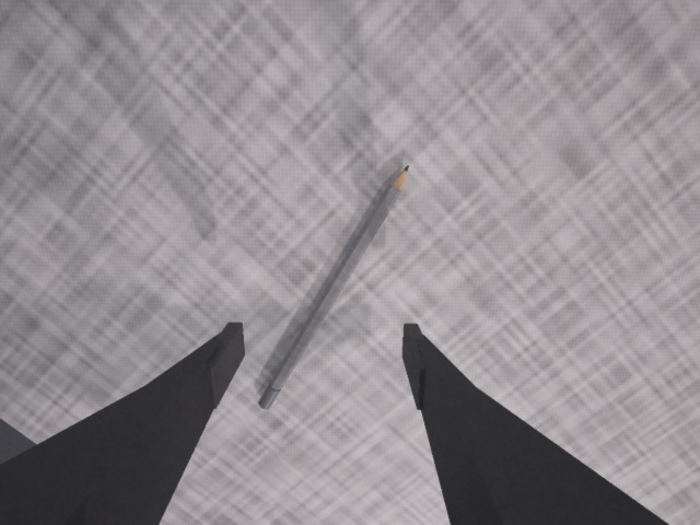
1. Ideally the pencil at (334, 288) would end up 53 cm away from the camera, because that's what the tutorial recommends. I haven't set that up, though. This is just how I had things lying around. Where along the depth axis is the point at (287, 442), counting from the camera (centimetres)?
19.8 cm.
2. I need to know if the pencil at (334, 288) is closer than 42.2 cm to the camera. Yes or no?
Yes.
